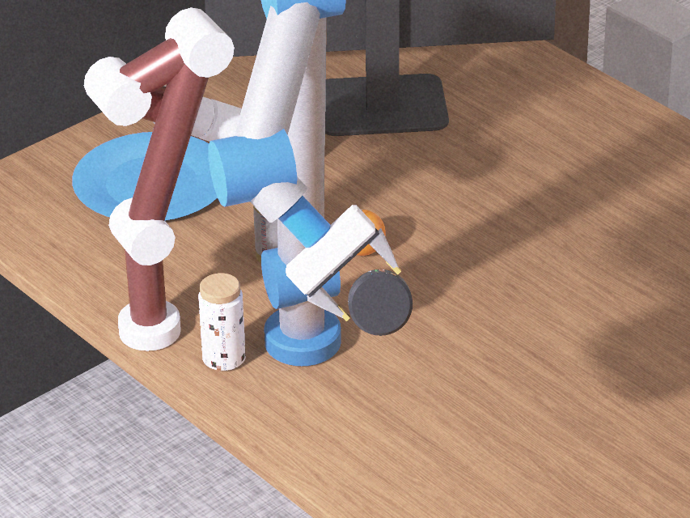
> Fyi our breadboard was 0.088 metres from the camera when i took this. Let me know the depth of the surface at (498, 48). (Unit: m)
4.34 metres
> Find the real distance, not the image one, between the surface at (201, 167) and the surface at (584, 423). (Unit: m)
0.88 metres
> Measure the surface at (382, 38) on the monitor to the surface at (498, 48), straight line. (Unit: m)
0.34 metres
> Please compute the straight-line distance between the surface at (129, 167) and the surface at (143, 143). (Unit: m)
0.06 metres
